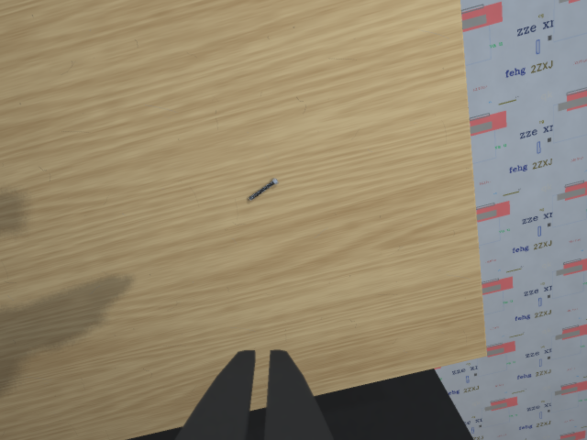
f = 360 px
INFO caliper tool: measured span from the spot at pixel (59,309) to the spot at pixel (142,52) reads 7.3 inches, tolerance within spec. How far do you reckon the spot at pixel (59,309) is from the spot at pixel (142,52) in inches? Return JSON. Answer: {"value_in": 7.3}
